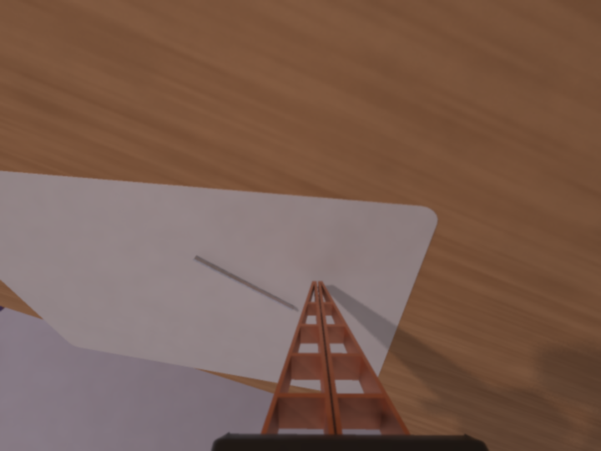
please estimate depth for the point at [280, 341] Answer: Approximately 8.9 inches
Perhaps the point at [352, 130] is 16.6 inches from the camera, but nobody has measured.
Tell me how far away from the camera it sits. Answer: Approximately 4.3 inches
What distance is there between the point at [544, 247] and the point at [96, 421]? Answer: Approximately 26.5 inches
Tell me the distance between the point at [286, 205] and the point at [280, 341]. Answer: Approximately 5.4 inches
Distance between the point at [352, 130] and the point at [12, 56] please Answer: Approximately 5.5 inches
